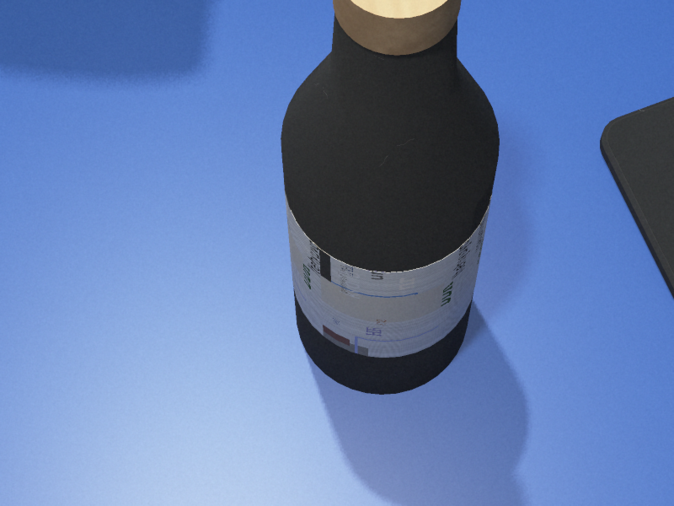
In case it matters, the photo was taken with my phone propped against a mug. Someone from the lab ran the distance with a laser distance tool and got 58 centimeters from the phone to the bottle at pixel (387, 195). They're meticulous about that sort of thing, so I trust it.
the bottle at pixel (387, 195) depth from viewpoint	58 centimeters
